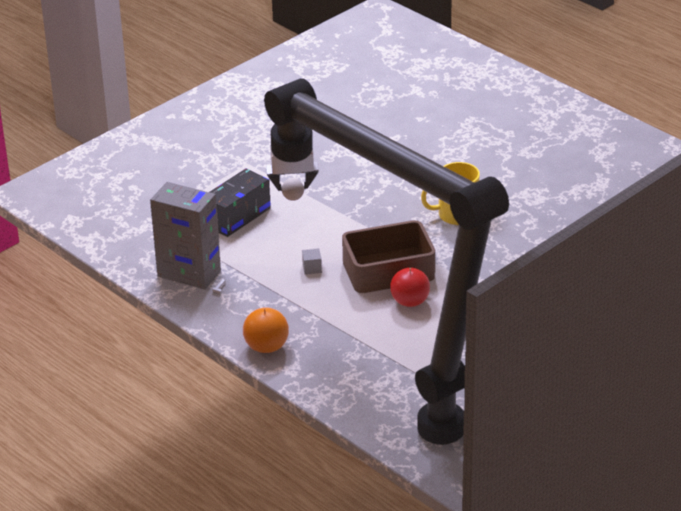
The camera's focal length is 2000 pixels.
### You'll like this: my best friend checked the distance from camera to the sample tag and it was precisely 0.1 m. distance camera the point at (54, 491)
4.59 m

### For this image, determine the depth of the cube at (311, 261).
3.7 m

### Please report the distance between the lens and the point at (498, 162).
4 m

